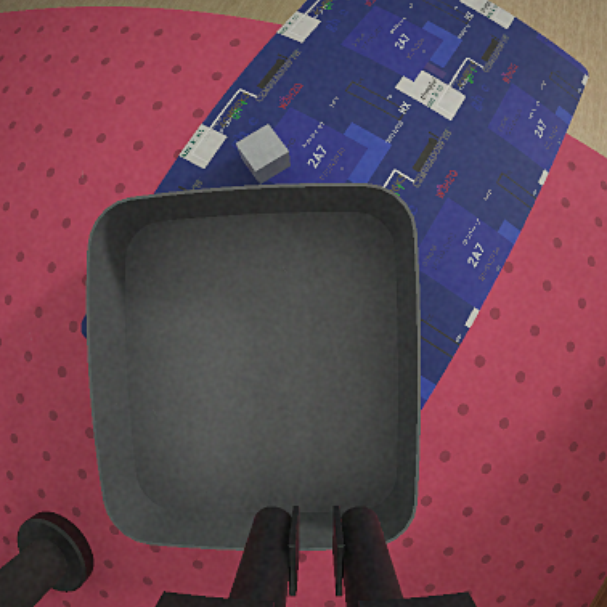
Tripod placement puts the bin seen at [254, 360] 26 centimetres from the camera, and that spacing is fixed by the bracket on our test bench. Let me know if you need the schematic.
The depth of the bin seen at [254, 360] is 26 centimetres.
